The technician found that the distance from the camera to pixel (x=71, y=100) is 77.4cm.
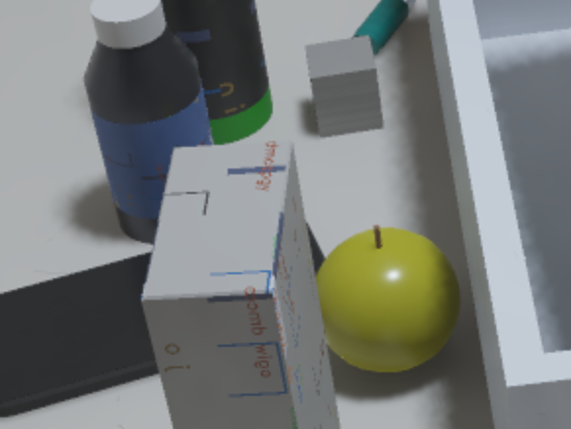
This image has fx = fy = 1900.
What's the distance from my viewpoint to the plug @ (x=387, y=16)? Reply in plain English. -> The plug @ (x=387, y=16) sits 77.4cm from the camera.
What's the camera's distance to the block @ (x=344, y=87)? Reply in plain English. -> The block @ (x=344, y=87) sits 71.6cm from the camera.
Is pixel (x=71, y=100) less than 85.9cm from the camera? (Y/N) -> Y
